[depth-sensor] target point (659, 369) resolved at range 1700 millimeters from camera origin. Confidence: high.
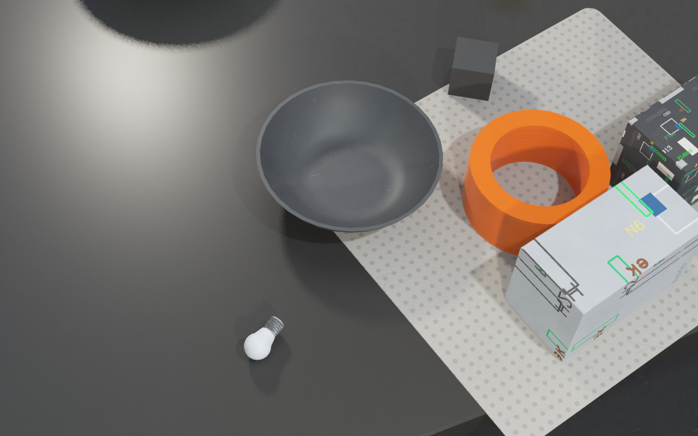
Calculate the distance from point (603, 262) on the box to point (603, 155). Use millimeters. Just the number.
118
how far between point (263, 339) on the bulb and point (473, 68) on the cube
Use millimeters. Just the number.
294
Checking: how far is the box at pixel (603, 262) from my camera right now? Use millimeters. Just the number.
814
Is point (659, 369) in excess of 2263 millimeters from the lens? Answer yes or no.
no
